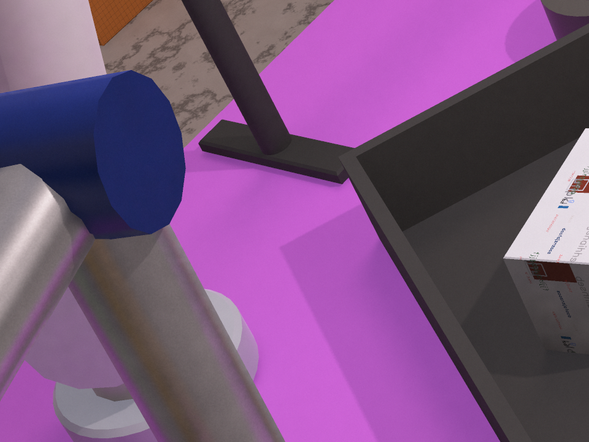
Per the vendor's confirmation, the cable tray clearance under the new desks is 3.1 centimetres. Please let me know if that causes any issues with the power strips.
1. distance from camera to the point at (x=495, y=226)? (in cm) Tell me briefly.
Depth: 131.9 cm.
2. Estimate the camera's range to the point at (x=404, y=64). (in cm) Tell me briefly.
Roughly 153 cm from the viewpoint.
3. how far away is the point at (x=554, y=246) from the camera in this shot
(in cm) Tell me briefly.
Roughly 114.8 cm.
